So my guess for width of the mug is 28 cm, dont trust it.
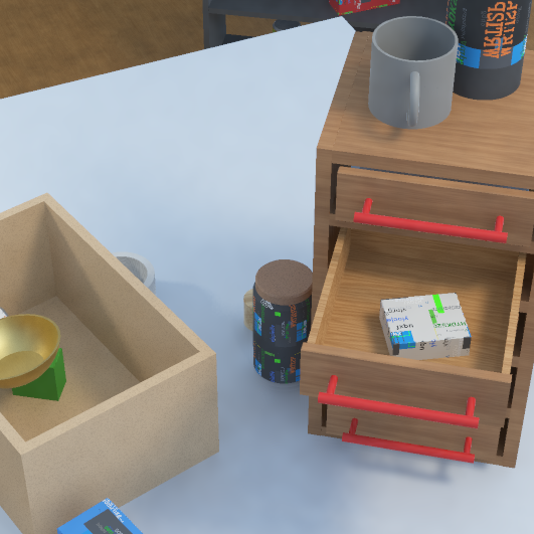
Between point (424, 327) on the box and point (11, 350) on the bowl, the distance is 58 cm.
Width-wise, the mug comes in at 9 cm.
